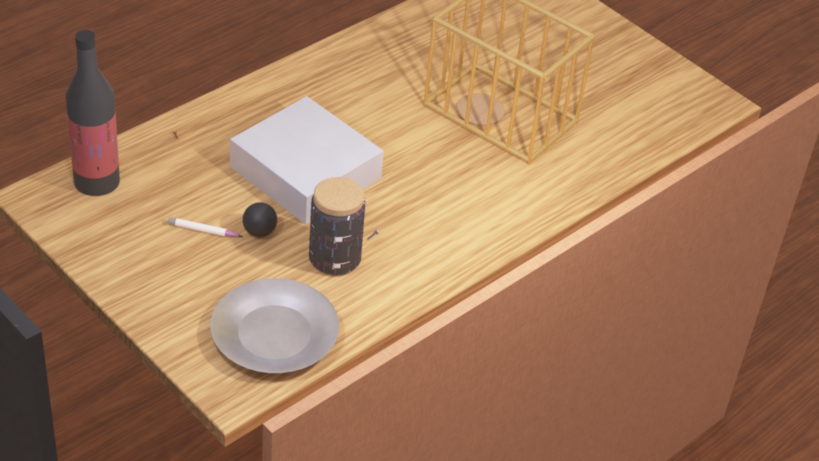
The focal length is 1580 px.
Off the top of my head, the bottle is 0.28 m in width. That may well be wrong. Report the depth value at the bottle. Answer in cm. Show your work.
Real span ≈ 7.5 cm
Edge pixels: (67, 115), (115, 111)
Span in pixels = √((115 − 67)² + (115 − 111)²) = 48 px
Distance from the camera = focal length × real span / span in pixels = 1580 × 7.5 / 48 = 246.9 cm
